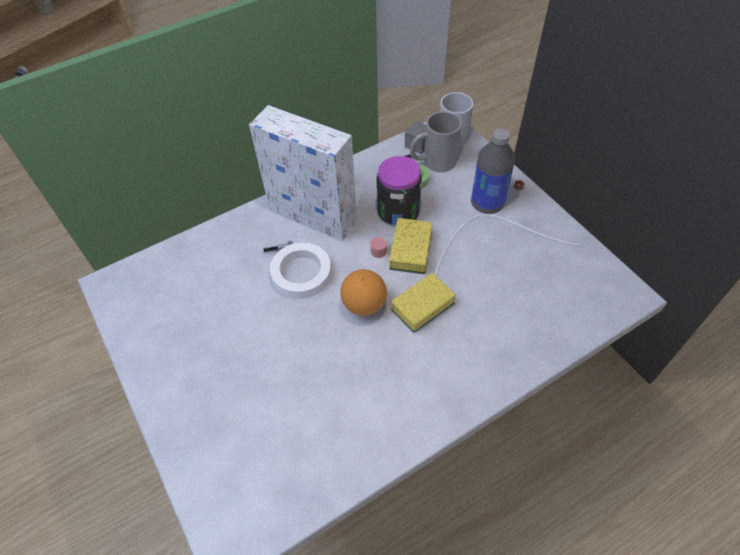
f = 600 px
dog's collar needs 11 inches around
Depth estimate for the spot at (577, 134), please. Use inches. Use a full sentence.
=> The camera sees the spot at (577, 134) at a depth of 56 inches.
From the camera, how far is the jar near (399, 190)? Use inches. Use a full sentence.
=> The camera sees the jar near (399, 190) at a depth of 42.9 inches.
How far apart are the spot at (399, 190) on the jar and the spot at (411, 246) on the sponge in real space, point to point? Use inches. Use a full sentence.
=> Measured point to point, the spot at (399, 190) on the jar and the spot at (411, 246) on the sponge are 4.2 inches apart.
